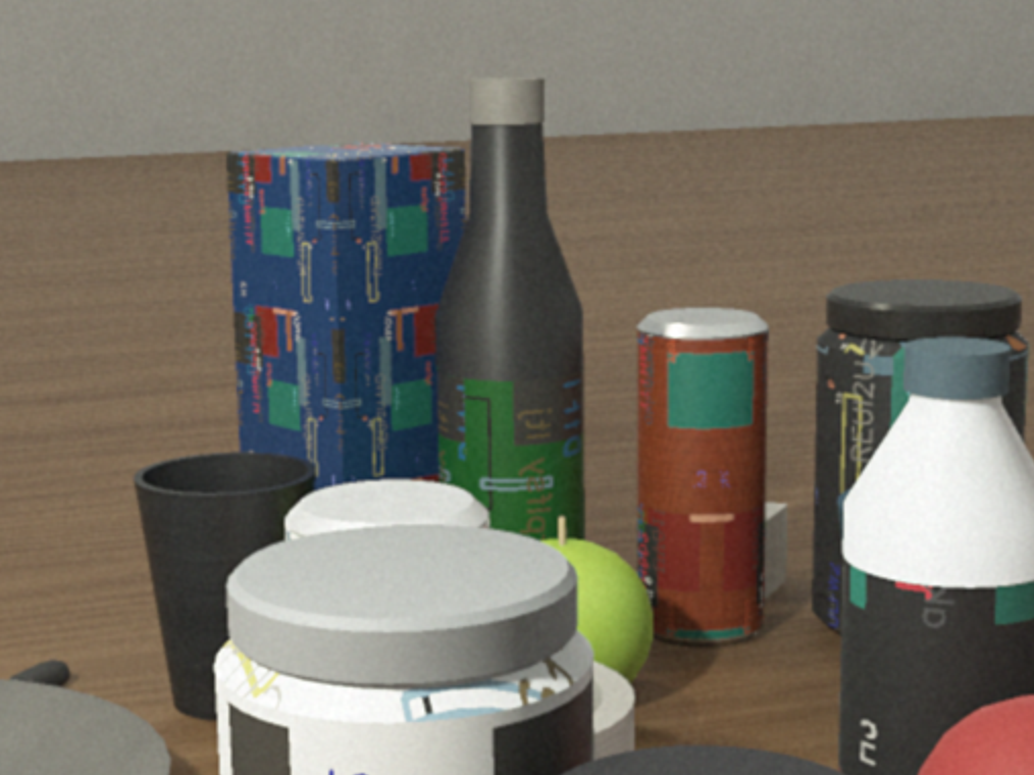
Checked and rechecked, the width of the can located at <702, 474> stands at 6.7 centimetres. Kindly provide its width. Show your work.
Real size = 6.7 cm (your figure)
No estimate is needed, so the answer is 6.7 cm.
